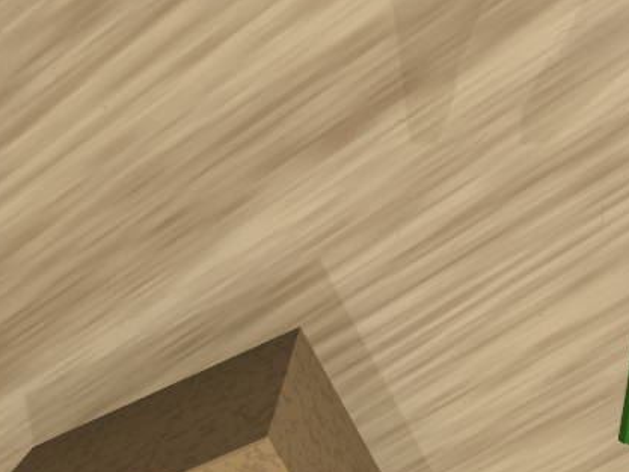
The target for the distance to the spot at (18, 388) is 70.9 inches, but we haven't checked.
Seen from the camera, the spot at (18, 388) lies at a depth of 10.5 inches.
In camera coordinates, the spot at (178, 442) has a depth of 8.1 inches.
